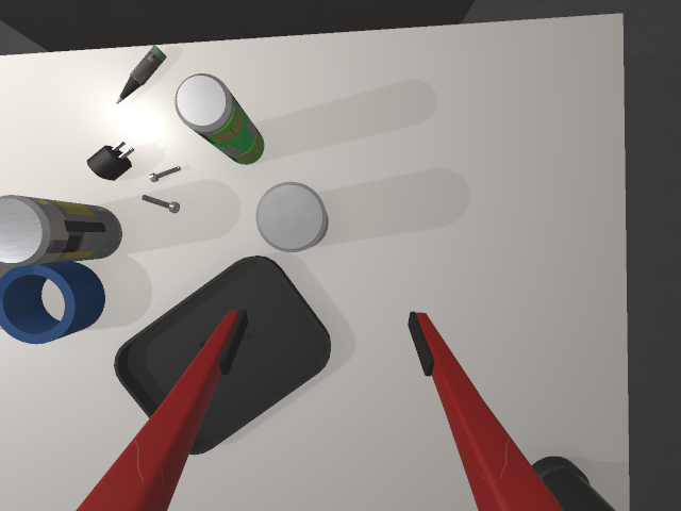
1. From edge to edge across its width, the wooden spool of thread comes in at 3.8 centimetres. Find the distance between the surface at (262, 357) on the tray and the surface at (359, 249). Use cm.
approx 20.9 centimetres
